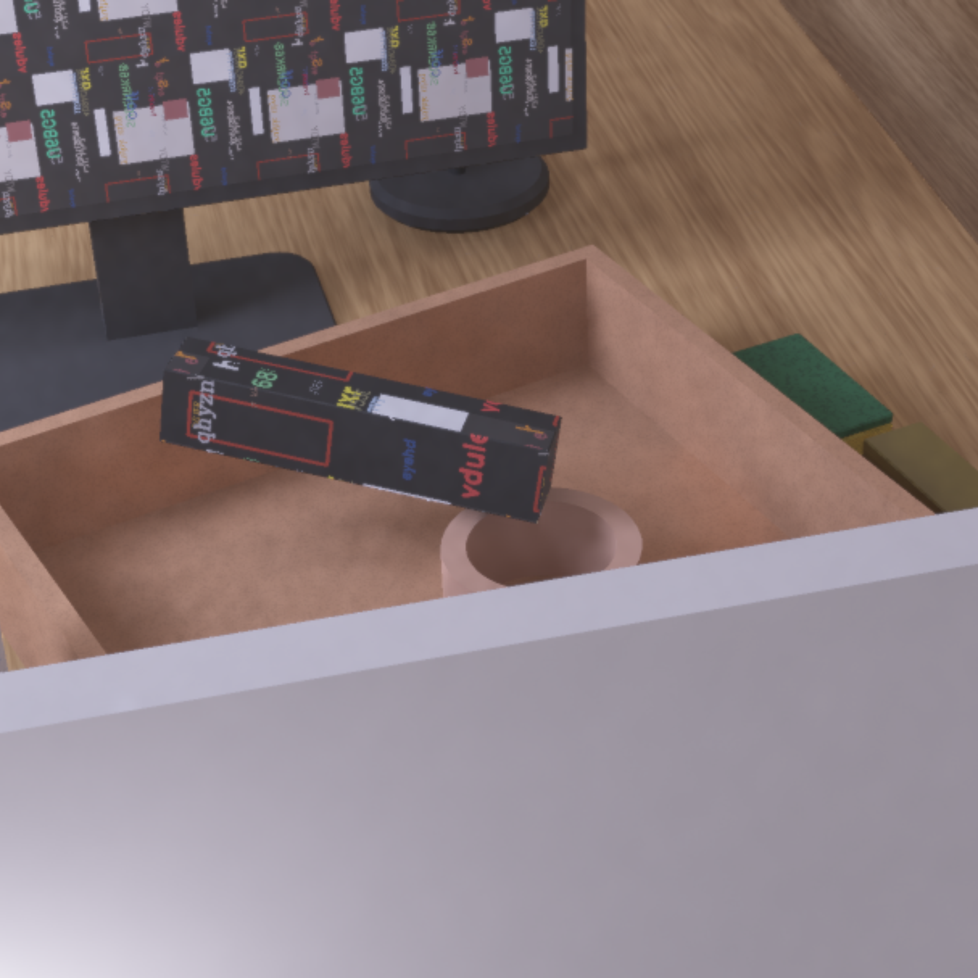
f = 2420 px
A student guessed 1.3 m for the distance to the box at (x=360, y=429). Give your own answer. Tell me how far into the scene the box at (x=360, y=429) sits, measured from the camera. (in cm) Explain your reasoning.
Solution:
Physical size: about 5.5 cm
Opposite edges: (345, 481), (368, 375)
Size in pixels = sqrt((368 - 345)^2 + (481 - 375)^2) = 108 px
Depth = focal length * physical size / size in pixels = 2420 * 5.5 / 108 = 123.2 cm
